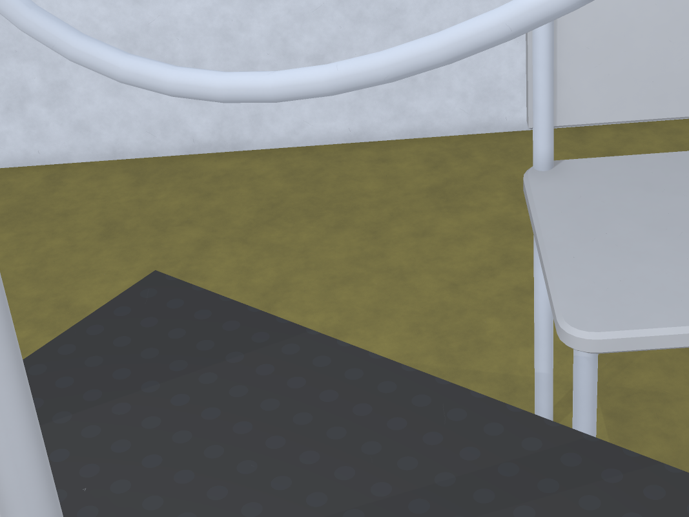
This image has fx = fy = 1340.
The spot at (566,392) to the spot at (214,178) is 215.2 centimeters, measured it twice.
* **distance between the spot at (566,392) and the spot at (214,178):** 215.2 centimeters
